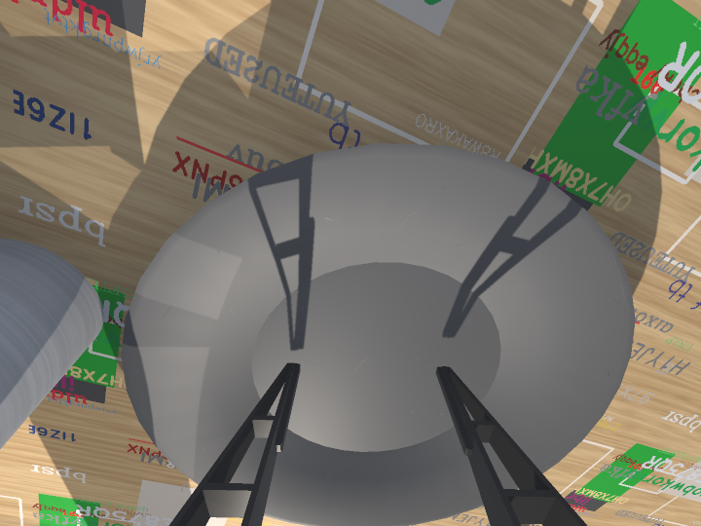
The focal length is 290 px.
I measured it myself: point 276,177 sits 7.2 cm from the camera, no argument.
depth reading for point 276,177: 7.2 cm.
